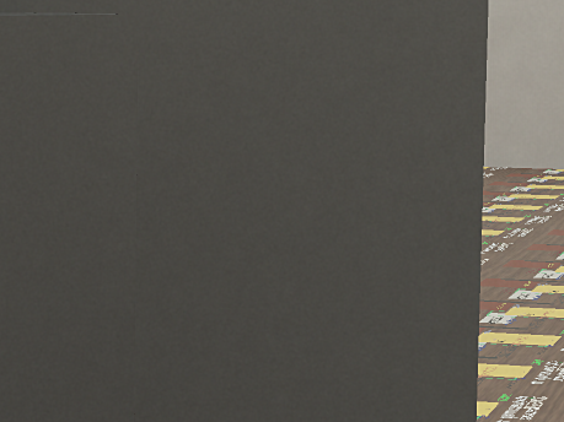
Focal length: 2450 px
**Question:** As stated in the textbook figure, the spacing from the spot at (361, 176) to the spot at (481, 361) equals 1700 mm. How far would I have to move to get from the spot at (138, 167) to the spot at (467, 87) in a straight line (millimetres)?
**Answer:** 235 mm

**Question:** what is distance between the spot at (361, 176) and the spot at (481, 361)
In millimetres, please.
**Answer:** 1700 mm

